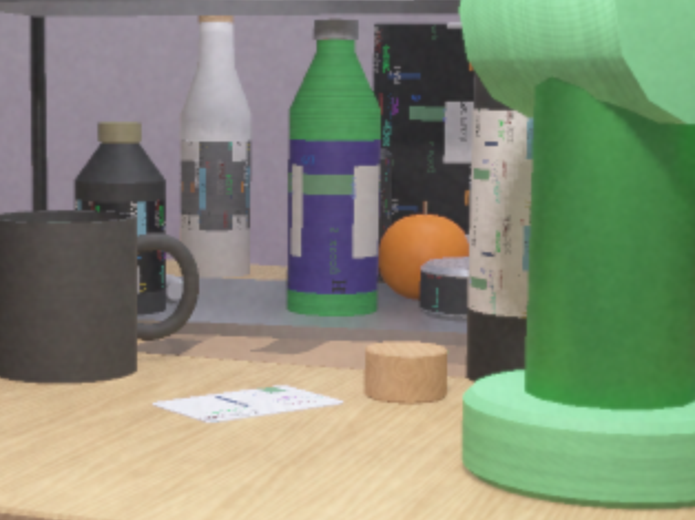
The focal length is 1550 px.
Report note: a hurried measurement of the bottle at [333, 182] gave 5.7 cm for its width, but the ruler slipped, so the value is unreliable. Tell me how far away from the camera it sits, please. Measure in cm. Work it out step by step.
True size ≈ 6.1 cm
Edge pixels: (288, 168), (379, 168)
Size in the image = 379 − 288 = 91 px
Depth = focal length × true size ÷ size in the image = 1550 × 6.1 ÷ 91 = 103.9 cm
